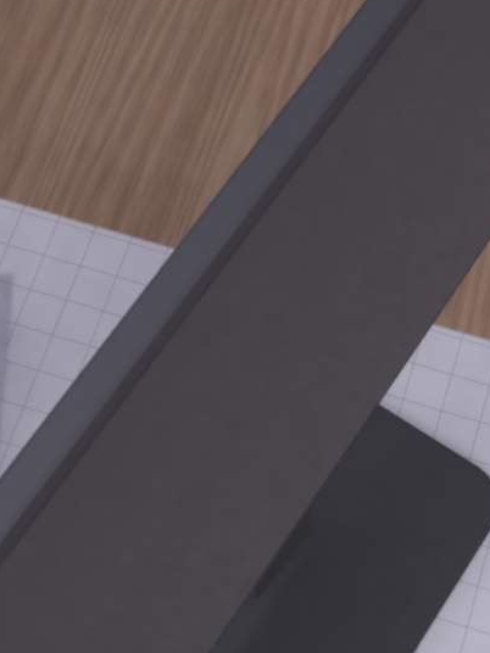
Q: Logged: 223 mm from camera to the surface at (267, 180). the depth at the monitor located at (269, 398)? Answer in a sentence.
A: The depth of the monitor located at (269, 398) is 323 mm.
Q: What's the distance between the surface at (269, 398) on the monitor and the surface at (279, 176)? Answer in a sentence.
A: The Euclidean distance from the surface at (269, 398) on the monitor to the surface at (279, 176) measures 107 mm.
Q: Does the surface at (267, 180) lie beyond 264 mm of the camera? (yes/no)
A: No
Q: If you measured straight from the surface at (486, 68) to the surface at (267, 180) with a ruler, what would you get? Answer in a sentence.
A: In the real scene, the surface at (486, 68) and the surface at (267, 180) are separated by 130 mm, point to point.
